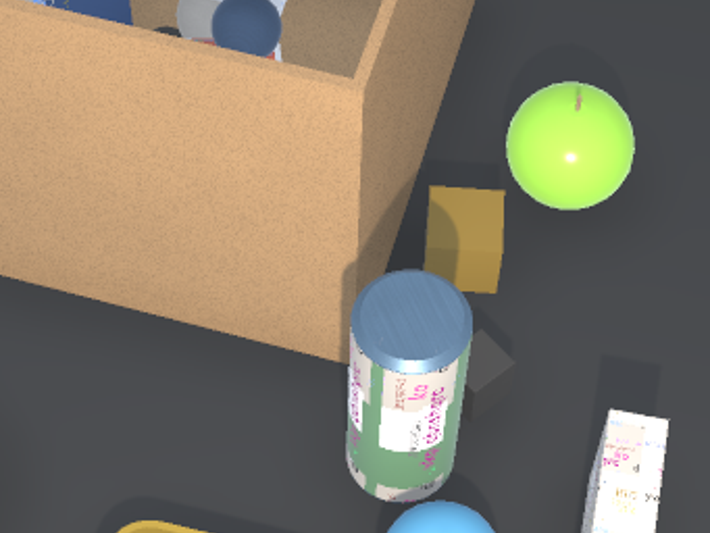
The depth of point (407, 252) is 93.7 cm.
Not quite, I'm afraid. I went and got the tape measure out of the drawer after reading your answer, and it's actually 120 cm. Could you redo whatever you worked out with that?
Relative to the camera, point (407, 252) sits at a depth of 120 cm.
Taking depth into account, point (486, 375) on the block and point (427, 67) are 20.7 cm apart.
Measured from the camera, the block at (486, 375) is 110 cm away.
